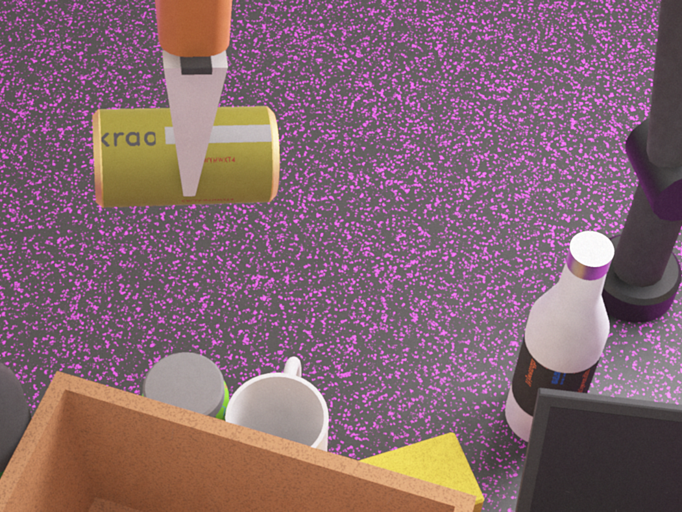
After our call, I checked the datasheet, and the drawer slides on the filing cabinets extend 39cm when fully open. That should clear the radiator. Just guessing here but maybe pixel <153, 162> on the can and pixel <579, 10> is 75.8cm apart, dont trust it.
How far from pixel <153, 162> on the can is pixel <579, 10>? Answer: Approx. 67.3cm.
